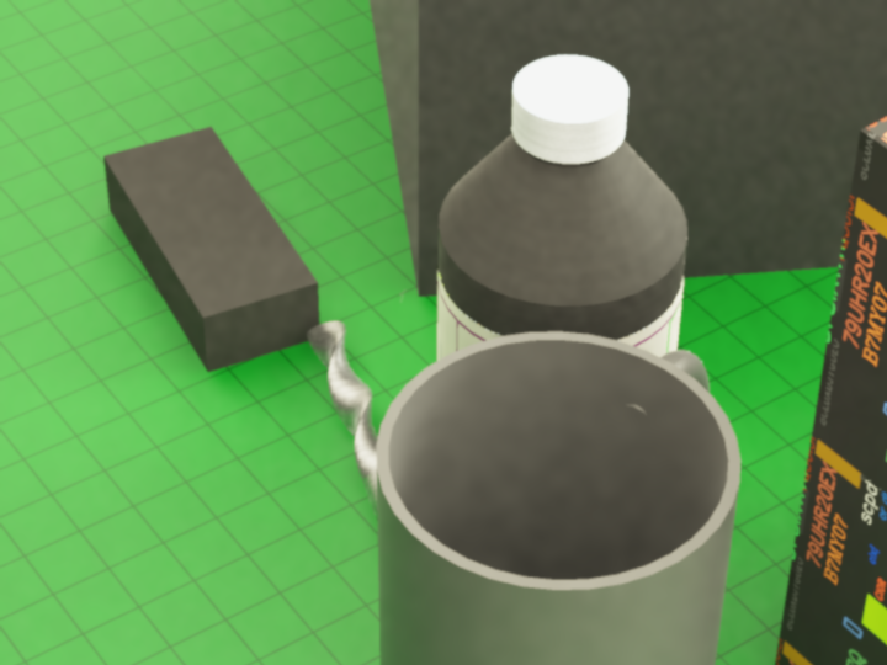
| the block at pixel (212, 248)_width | 0.044m |
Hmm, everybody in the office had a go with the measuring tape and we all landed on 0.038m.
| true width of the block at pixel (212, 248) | 0.038m |
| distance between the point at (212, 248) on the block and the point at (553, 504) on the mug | 0.15m |
